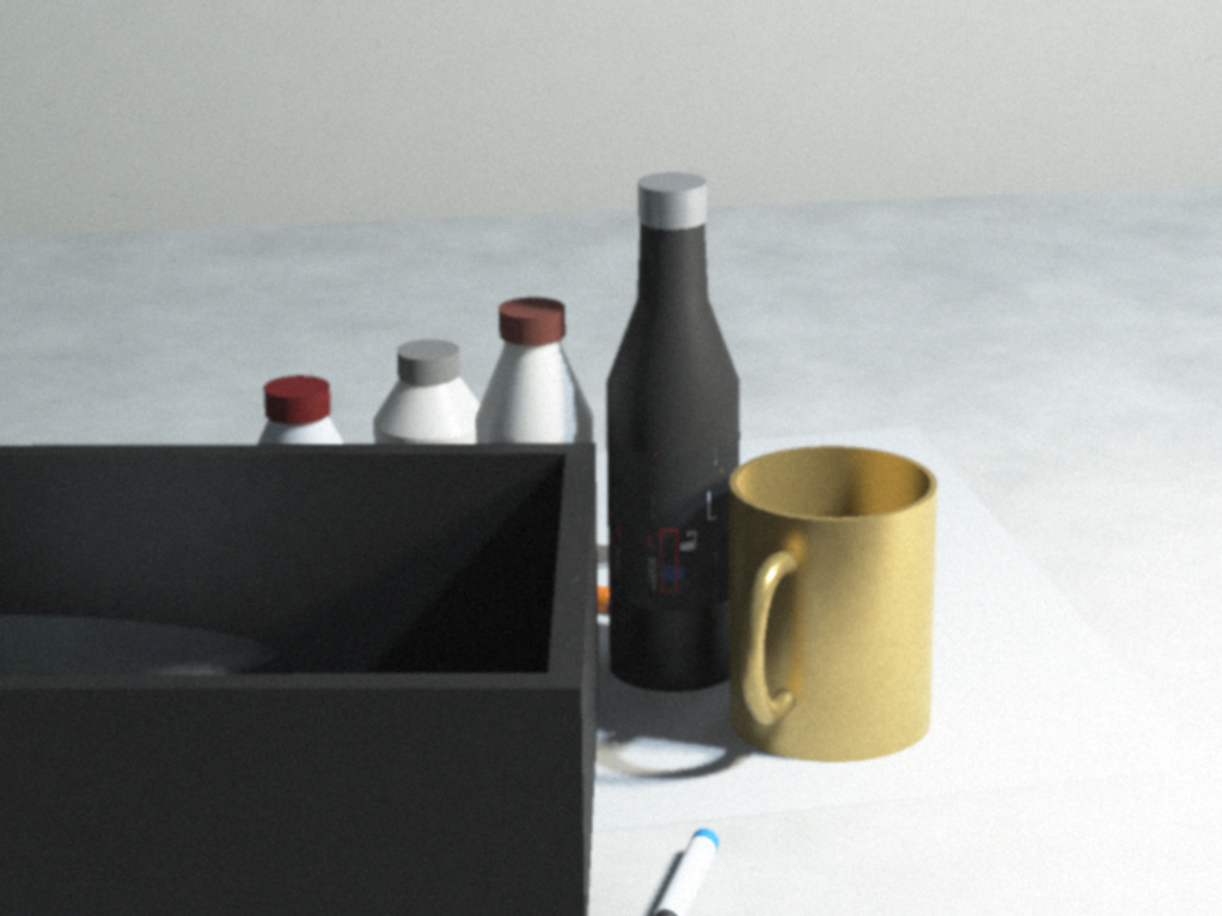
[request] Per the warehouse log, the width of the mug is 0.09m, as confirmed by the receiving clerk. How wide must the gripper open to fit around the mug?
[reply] 0.09m
